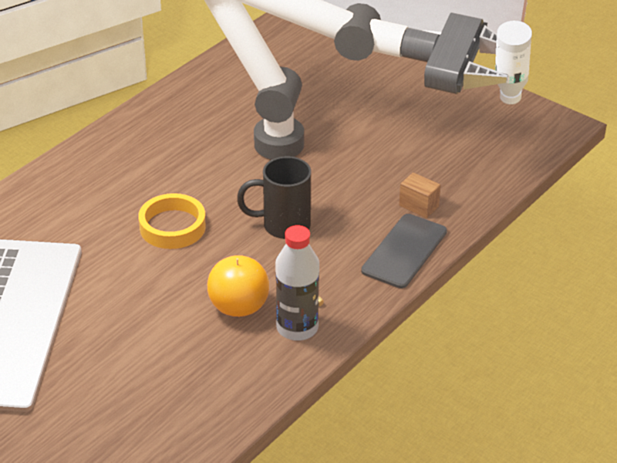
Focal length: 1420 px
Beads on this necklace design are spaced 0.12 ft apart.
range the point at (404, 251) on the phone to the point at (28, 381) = 1.8 ft
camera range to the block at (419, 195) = 6.6 ft
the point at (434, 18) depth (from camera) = 9.5 ft
